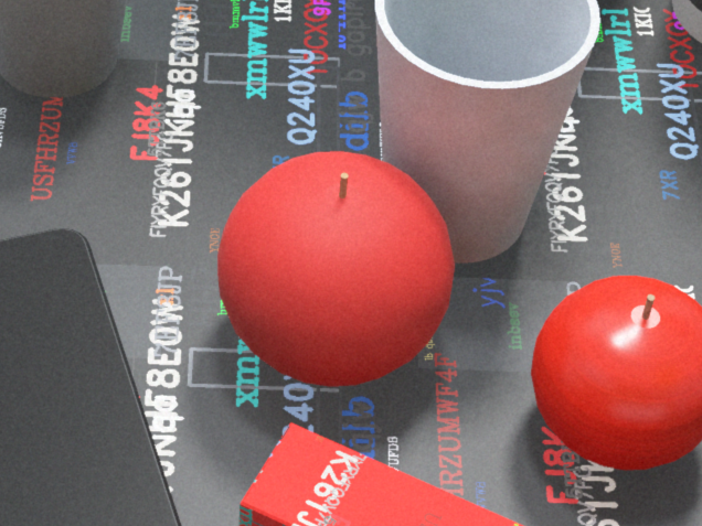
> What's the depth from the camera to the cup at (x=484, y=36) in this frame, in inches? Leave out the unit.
29.7
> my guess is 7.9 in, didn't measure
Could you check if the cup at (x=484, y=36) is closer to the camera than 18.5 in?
No.
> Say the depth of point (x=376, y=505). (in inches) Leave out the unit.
25.2
